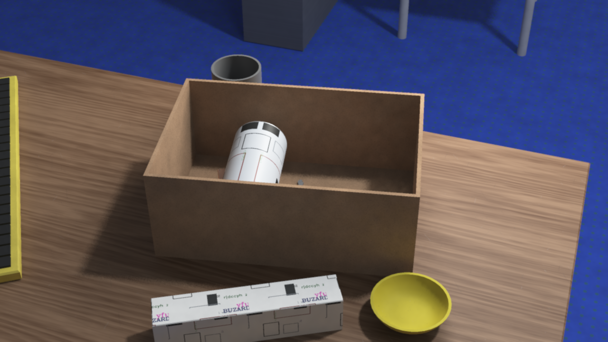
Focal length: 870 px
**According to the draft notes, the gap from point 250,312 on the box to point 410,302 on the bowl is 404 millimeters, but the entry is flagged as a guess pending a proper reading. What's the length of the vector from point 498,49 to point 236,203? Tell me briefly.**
About 1968 millimeters apart.

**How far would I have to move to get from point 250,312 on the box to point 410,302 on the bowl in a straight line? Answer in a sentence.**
I get 183 millimeters.

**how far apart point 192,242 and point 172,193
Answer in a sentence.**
They're about 74 millimeters apart.

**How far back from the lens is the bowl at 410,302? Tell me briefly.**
Estimated at 958 millimeters.

